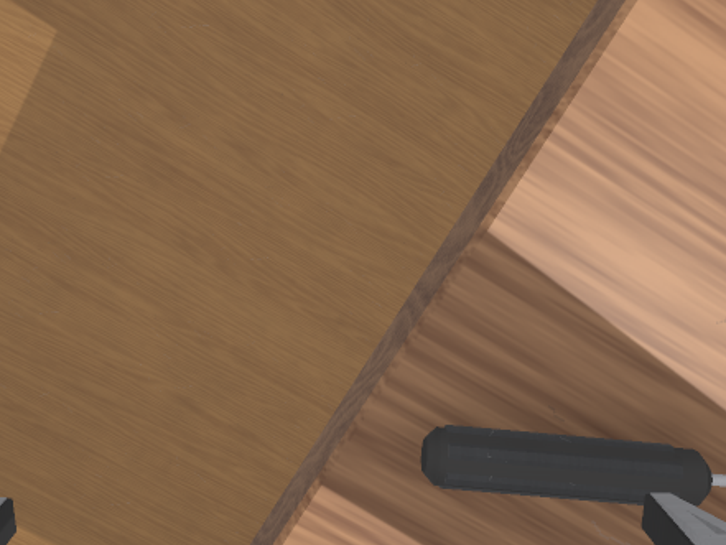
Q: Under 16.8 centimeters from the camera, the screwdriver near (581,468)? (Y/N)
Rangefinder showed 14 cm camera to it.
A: Y
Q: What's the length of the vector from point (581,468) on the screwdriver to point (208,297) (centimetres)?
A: 59 centimeters
